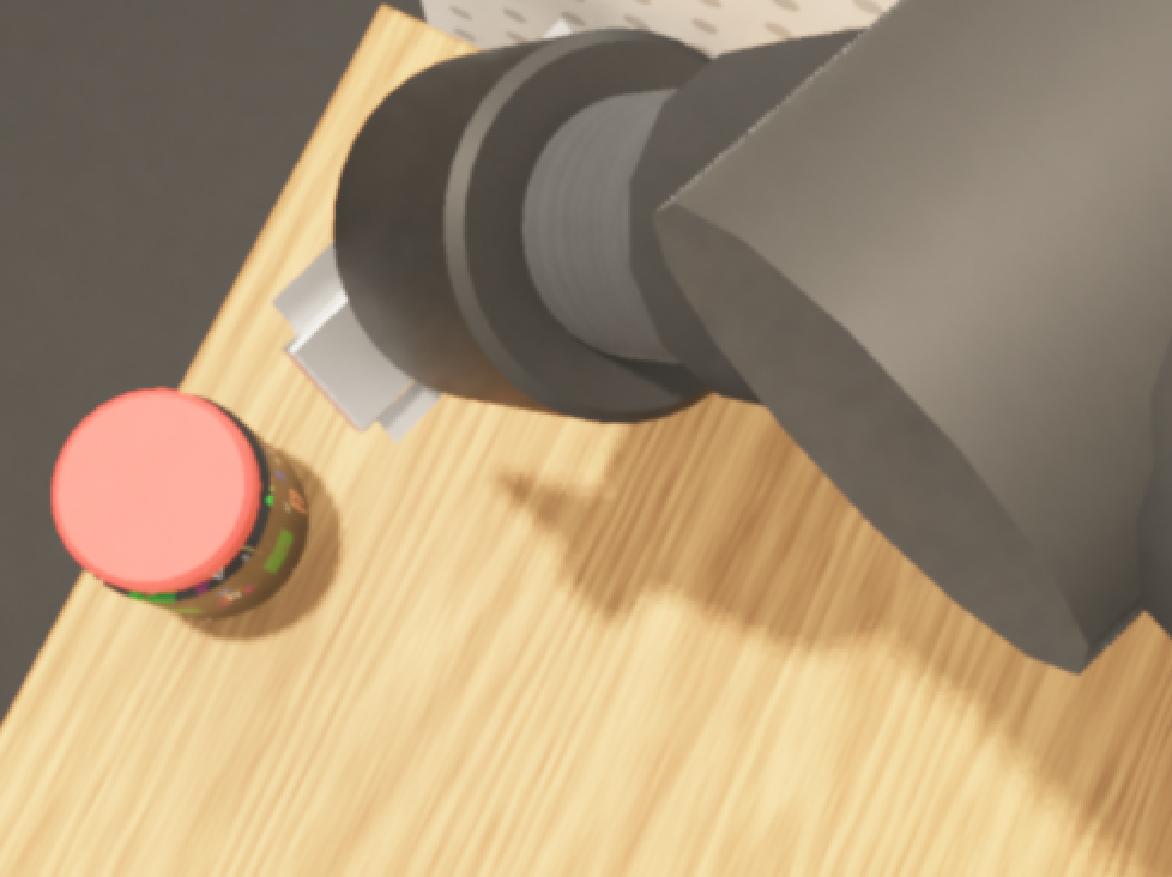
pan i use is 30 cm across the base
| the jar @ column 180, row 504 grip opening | 5.8 cm |
